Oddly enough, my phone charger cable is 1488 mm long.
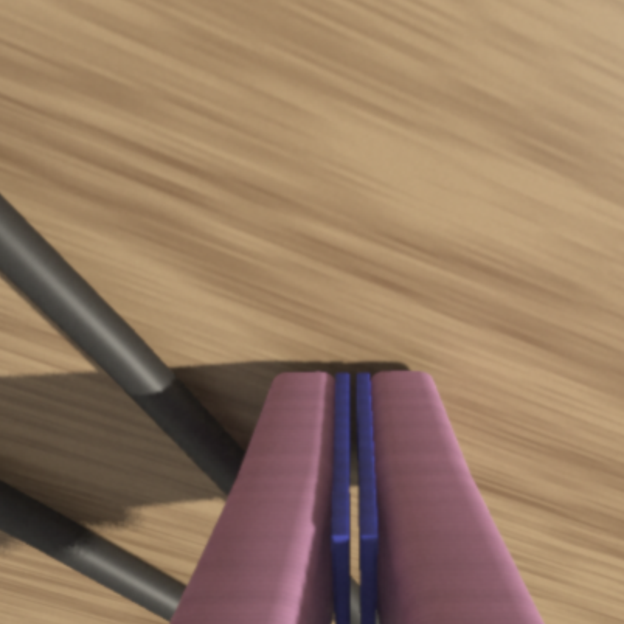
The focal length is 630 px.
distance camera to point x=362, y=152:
68 mm
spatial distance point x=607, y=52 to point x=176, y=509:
85 mm
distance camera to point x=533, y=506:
93 mm
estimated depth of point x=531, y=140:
65 mm
